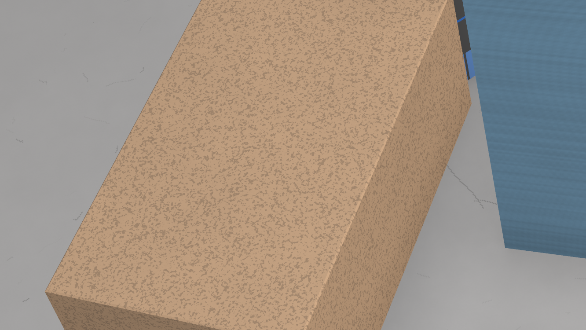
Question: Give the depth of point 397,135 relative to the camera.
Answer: Roughly 860 mm.

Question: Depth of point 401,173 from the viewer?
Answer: Roughly 876 mm from the viewpoint.

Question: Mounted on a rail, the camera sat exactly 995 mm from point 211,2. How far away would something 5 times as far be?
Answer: That comes to 4975 mm.

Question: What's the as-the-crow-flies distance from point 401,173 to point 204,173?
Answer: It comes to 106 mm.

